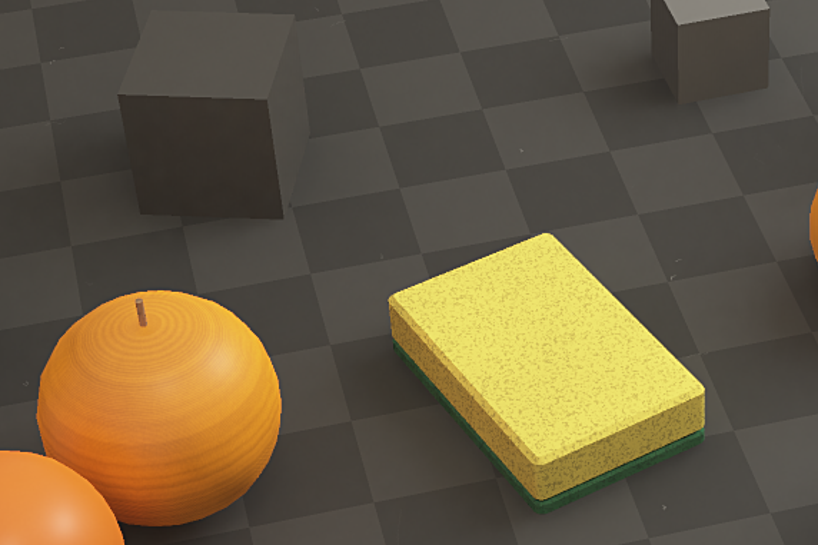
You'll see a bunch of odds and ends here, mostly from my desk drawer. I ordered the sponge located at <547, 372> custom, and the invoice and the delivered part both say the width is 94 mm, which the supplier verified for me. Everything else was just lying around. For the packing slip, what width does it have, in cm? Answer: 9.4 cm
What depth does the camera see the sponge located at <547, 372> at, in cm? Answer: 112.3 cm
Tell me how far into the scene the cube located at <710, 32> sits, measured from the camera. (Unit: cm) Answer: 130.7 cm
